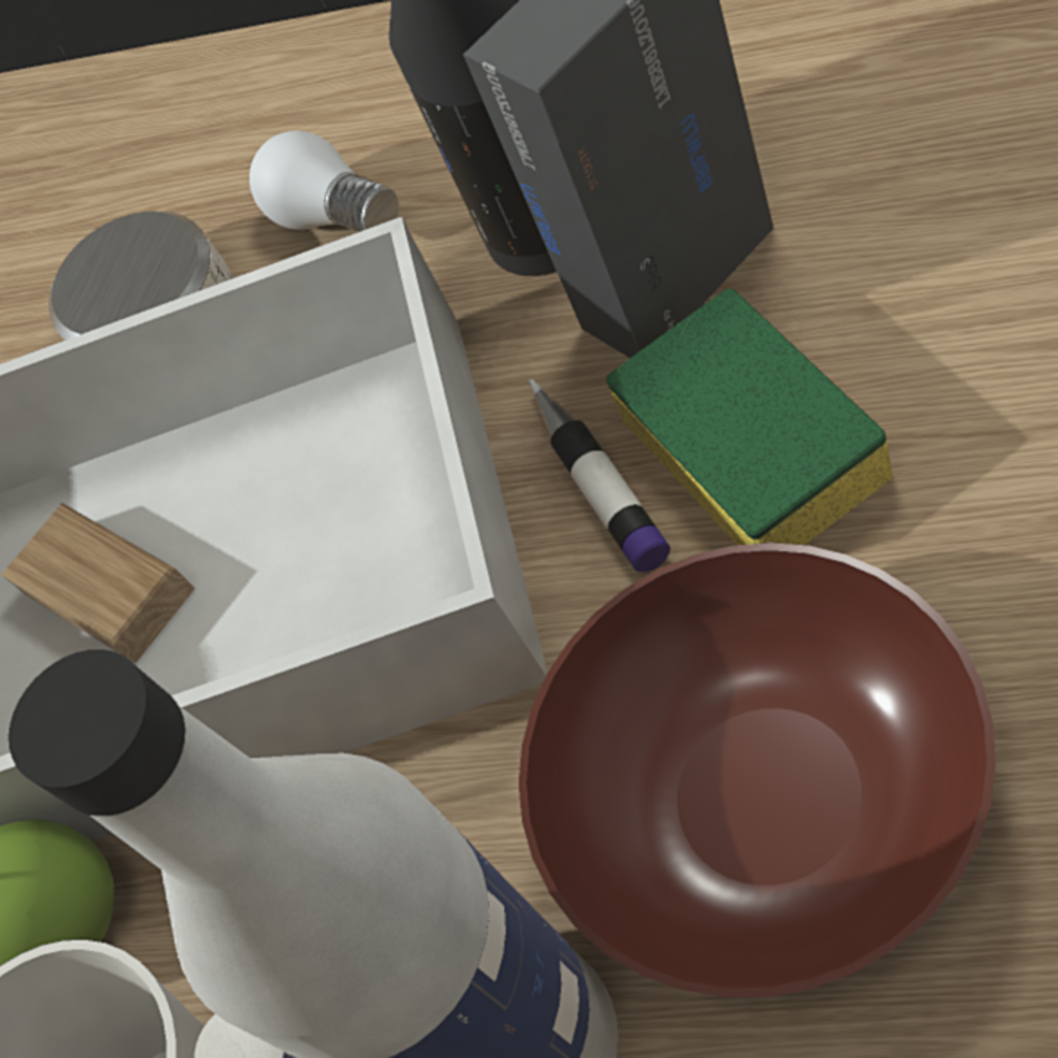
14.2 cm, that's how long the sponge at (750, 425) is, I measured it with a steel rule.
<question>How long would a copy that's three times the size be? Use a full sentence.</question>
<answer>That would be 42.6 cm.</answer>
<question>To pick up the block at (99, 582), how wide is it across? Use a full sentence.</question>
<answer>The true width of the block at (99, 582) is 5.5 cm.</answer>
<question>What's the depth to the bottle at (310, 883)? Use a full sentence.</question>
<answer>Seen from the camera, the bottle at (310, 883) lies at a depth of 48.1 cm.</answer>
